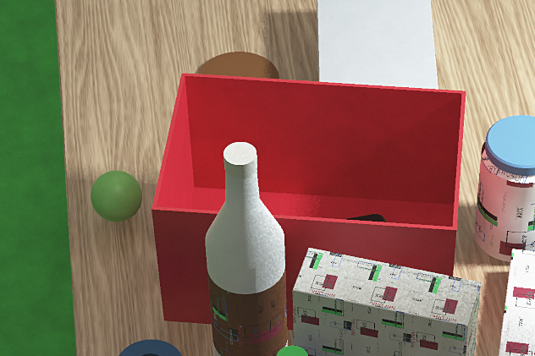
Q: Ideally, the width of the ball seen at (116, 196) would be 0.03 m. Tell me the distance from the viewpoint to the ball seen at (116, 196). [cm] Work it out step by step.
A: Actual span ≈ 5.5 cm
Endpoints: (98, 214), (134, 178)
Span in the image = √((134 - 98)² + (214 - 178)²) = 51 px
Focal length ≈ 1790 px
Depth = focal length × actual span / span in the image = 1790 × 5.5 / 51 = 193.0 cm
